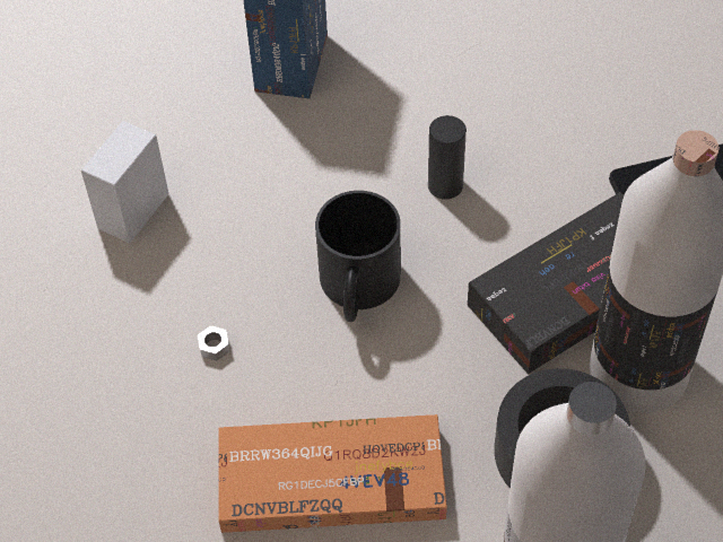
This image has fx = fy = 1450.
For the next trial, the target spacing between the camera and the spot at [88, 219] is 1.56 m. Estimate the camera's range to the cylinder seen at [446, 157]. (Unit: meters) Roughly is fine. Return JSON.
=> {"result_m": 1.35}
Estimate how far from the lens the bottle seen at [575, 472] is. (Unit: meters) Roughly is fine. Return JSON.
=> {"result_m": 0.94}
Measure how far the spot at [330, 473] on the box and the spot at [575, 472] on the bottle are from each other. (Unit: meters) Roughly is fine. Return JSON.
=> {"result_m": 0.32}
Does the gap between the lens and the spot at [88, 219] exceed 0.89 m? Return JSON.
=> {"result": true}
